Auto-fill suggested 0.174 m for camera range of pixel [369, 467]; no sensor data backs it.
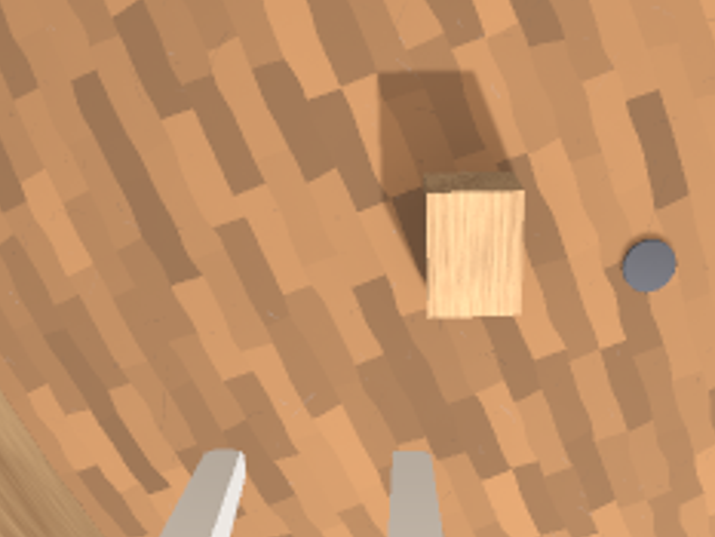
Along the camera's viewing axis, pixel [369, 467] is 0.348 m out.
